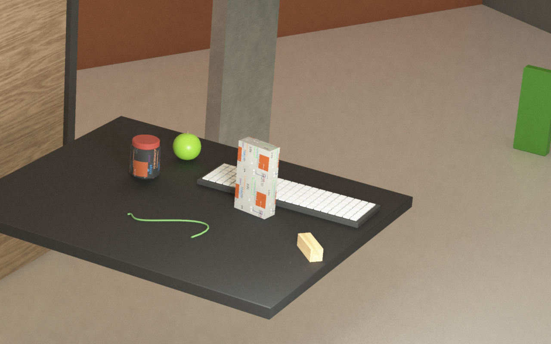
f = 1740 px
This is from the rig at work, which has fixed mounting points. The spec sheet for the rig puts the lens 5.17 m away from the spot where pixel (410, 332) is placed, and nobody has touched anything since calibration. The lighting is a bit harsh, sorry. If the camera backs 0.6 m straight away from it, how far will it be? That comes to 5.77 m.
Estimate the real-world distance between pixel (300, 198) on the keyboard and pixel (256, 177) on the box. I get 0.16 m.
